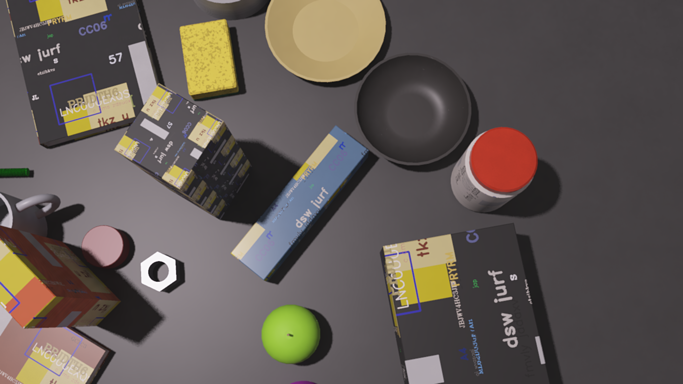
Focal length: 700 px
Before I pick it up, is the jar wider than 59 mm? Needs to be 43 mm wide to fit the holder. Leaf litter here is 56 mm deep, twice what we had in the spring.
yes
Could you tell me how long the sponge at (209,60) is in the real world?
91 mm
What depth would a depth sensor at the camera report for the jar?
695 mm
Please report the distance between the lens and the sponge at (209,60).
822 mm
